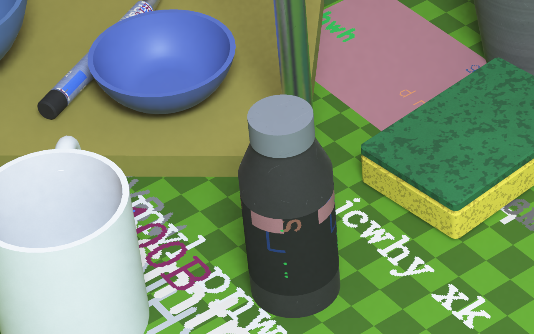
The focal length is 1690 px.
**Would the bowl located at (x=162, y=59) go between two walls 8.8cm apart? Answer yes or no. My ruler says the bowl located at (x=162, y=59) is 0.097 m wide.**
No

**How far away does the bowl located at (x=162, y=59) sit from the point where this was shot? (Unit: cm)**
116

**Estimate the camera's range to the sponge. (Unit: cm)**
105.1

